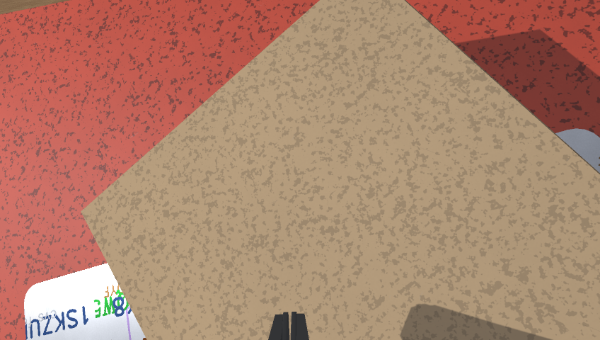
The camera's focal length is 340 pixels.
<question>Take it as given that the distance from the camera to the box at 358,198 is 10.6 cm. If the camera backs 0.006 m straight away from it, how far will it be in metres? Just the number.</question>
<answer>0.112</answer>
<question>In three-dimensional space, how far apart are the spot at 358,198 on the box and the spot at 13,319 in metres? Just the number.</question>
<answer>0.242</answer>
